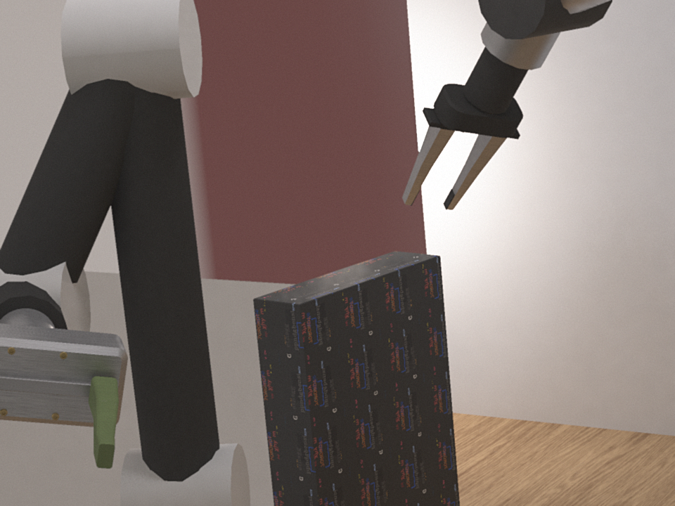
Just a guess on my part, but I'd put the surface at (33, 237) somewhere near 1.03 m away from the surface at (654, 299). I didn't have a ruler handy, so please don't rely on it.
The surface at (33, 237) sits 1.29 m from the camera.
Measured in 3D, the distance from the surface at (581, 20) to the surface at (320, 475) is 0.47 m.
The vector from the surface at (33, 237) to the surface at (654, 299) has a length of 0.88 m.
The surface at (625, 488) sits 1.83 m from the camera.
